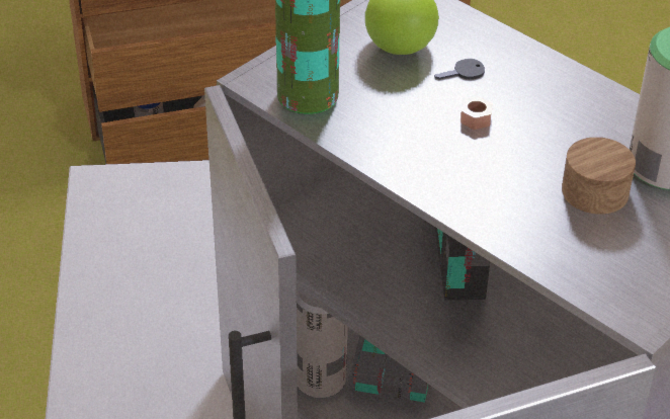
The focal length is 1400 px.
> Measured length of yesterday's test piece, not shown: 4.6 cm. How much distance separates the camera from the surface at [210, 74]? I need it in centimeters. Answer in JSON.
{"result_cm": 282.1}
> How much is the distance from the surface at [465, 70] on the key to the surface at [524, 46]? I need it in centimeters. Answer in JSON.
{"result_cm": 7.1}
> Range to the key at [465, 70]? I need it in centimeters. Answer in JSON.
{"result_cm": 123.2}
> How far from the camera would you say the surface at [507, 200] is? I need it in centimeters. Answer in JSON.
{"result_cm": 111.2}
